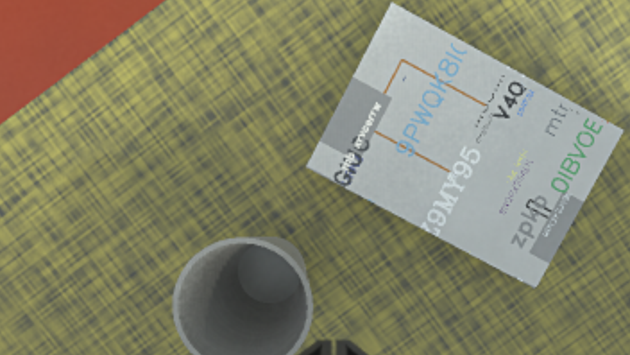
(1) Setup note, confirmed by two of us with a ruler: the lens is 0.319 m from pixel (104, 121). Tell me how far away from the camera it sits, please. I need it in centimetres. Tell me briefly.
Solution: The camera is 31.9 centimeters from pixel (104, 121).
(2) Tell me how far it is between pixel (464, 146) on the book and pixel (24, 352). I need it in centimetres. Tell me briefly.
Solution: It comes to 33.6 centimeters.
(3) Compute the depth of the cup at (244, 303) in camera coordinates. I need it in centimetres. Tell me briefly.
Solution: The camera is 29.4 centimeters from the cup at (244, 303).
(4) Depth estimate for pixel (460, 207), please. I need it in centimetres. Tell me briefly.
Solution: 28.5 centimeters.
